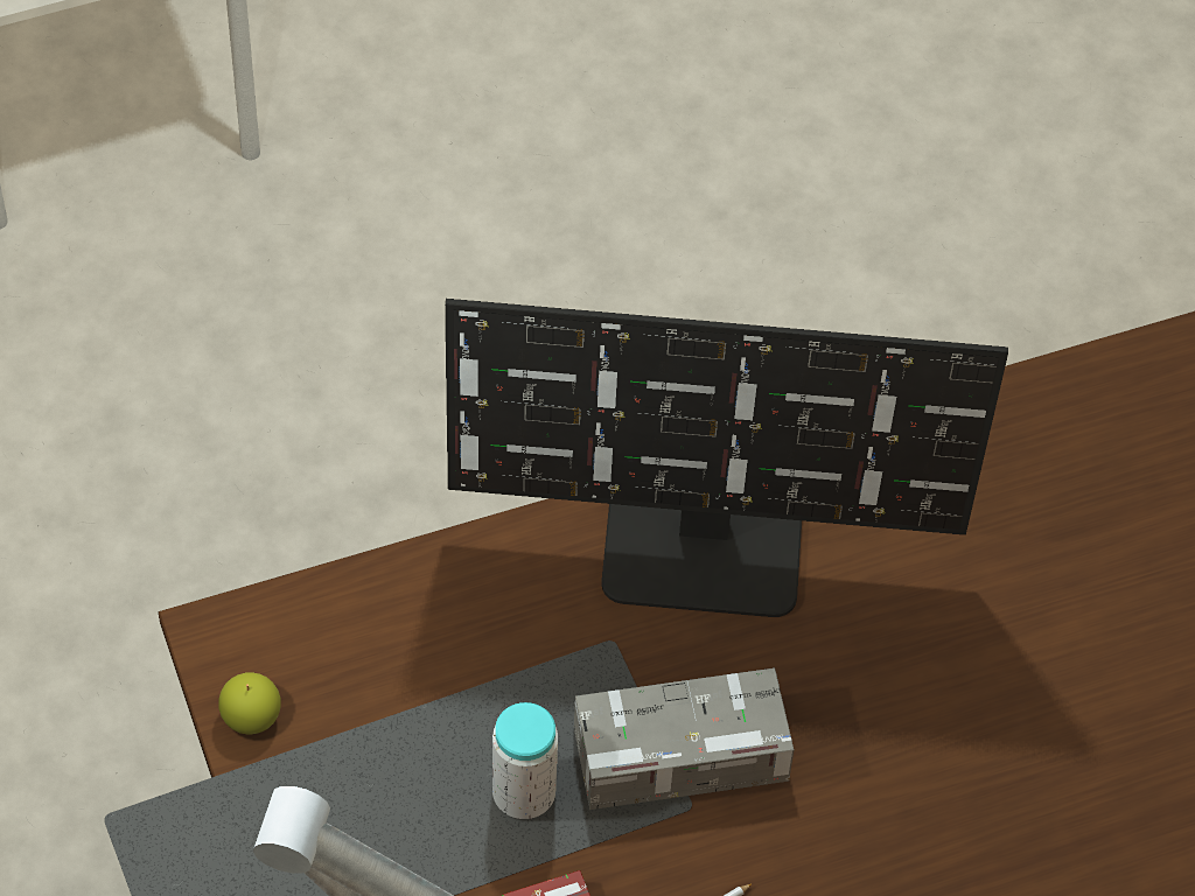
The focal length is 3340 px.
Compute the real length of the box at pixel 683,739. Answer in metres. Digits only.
0.23
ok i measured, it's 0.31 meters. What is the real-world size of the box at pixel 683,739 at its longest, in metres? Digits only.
0.31
